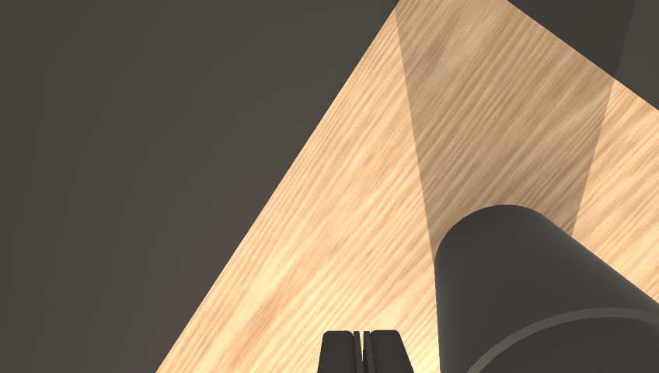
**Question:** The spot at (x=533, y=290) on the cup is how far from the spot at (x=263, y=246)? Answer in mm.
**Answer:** 120 millimeters

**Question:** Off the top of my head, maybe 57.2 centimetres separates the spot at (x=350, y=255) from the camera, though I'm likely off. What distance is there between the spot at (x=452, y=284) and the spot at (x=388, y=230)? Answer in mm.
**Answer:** 47 millimeters

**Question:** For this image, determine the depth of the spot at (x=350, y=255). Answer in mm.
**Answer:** 247 millimeters

